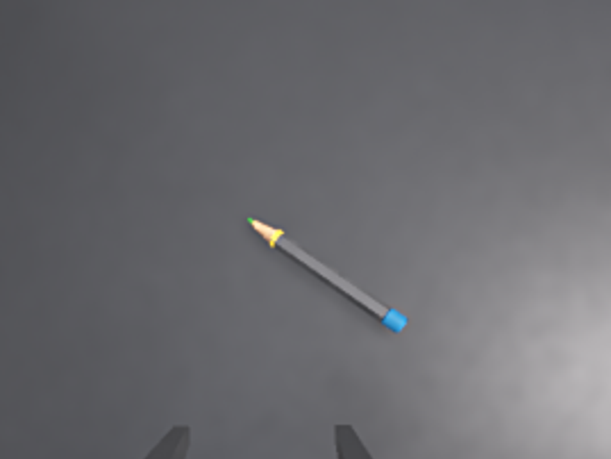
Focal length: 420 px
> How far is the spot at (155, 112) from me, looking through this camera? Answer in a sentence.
Seen from the camera, the spot at (155, 112) lies at a depth of 29.8 centimeters.
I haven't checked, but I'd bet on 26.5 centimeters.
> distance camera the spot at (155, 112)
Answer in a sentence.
The range from the camera to the spot at (155, 112) is 29.8 centimeters.
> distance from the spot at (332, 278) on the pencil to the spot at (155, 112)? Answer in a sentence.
A string stretched from the spot at (332, 278) on the pencil to the spot at (155, 112) would measure 17.1 centimeters.
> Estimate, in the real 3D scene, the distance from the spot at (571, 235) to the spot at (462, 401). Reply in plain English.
Straight-line distance, the spot at (571, 235) to the spot at (462, 401): 10.2 centimeters.
